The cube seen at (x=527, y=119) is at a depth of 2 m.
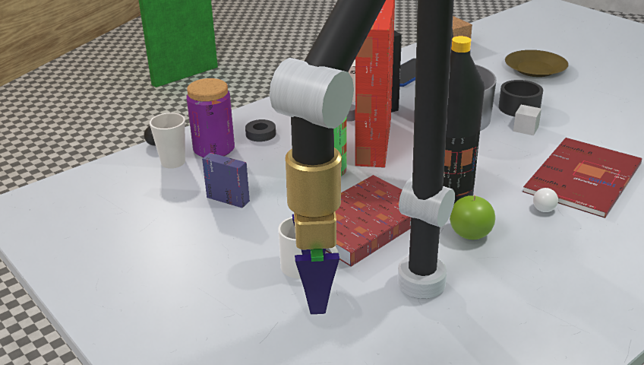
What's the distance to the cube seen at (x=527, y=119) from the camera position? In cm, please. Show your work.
Distance from the camera ≈ 200.0 cm, as given
There's nothing to calculate: the depth is 200.0 cm.
